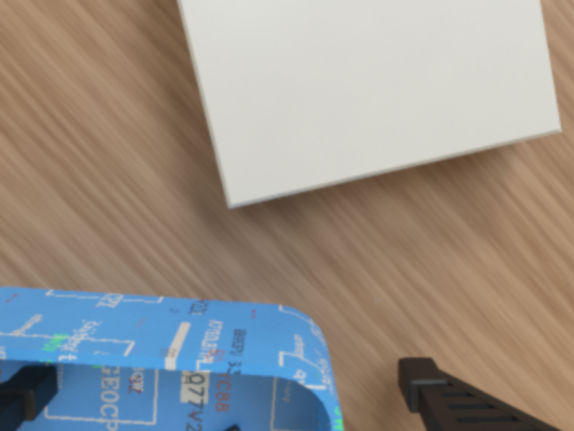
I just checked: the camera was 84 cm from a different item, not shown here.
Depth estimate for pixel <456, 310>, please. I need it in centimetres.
Measured from the camera, pixel <456, 310> is 15.7 cm away.
